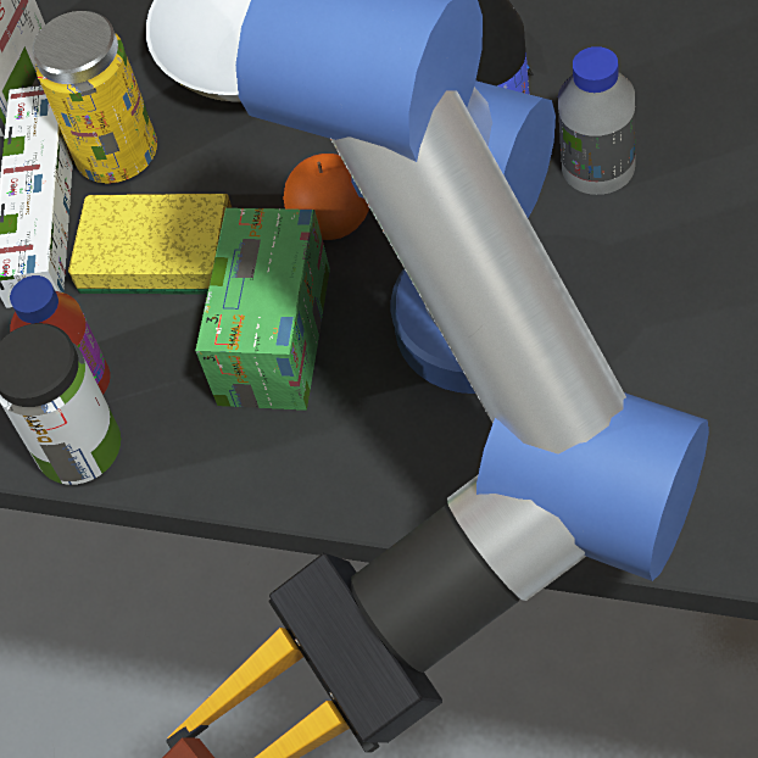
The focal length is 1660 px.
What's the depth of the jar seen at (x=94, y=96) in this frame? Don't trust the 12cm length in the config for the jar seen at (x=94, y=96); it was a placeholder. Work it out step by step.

Real size: about 13.8 cm
Edge pixels: (62, 15), (127, 179)
Size in the image = sqrt((127 - 62)^2 + (179 - 15)^2) = 176 px
Depth = focal length * real size / size in the image = 1660 * 13.8 / 176 = 130.2 cm
